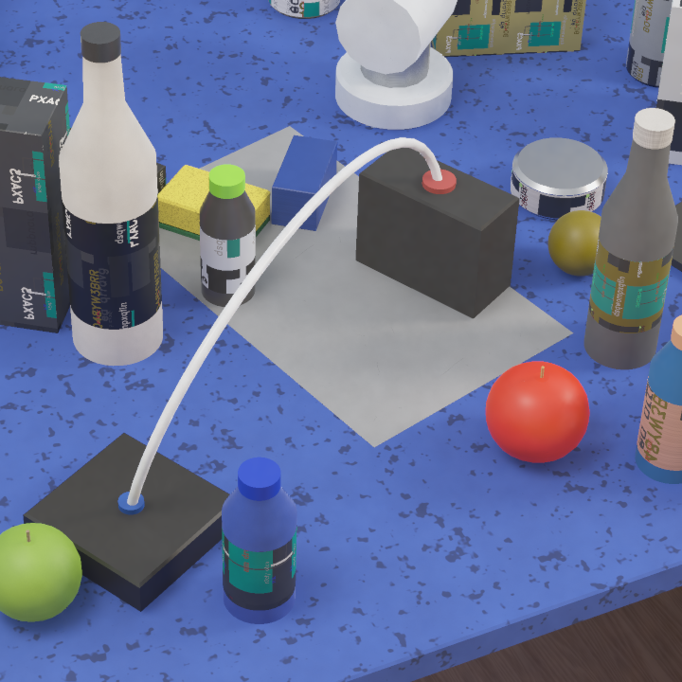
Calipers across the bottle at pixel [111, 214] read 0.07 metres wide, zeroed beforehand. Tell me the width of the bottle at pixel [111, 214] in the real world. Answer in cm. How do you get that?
Real span ≈ 7.0 cm (your figure)
So the width is 7.0 cm.
